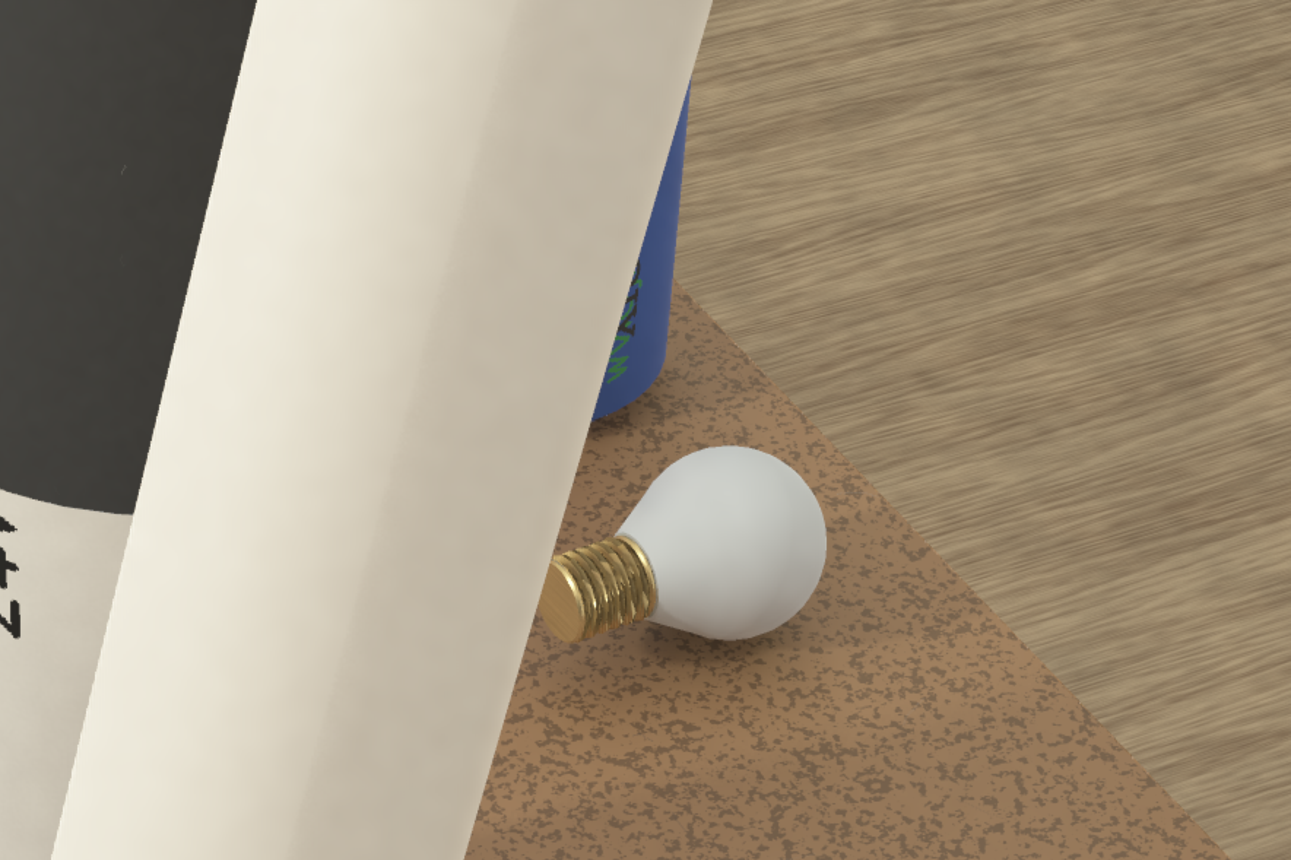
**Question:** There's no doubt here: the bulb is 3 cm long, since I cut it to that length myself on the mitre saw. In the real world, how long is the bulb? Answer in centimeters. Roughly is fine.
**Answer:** Along its longest axis, the bulb measures 3 cm.

